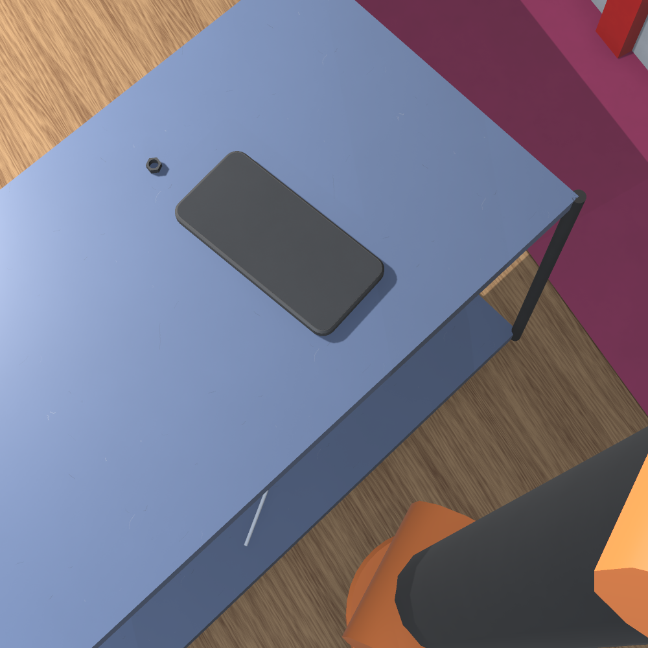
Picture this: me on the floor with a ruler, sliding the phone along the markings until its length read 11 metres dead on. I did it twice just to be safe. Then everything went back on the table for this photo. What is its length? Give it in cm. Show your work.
11 metres can't be right, so I'll go by the picture.
Distance ≈ 79.5 cm
Opposite edges: (202, 178), (357, 304)
Apparent span = √((357 − 202)² + (304 − 178)²) = 200 px
Focal length ≈ 1160 px
Real span = distance × apparent span ÷ focal length = 79.5 × 200 ÷ 1160 = 13.7 cm
